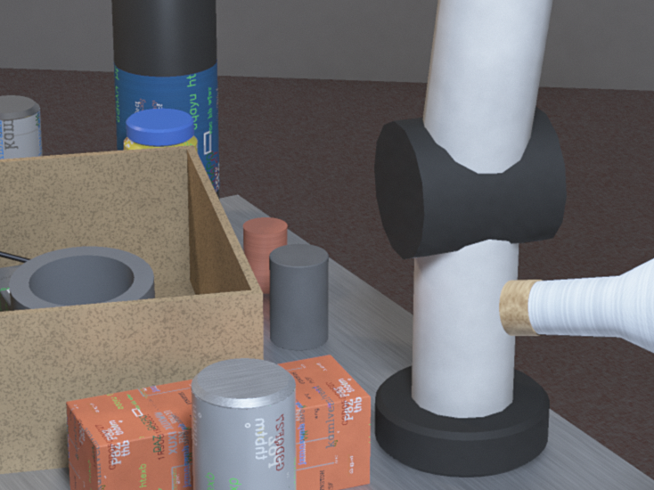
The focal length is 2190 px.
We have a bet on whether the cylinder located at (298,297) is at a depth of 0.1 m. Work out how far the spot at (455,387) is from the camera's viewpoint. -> 1.51 m.
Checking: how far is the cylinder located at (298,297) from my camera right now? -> 1.68 m.
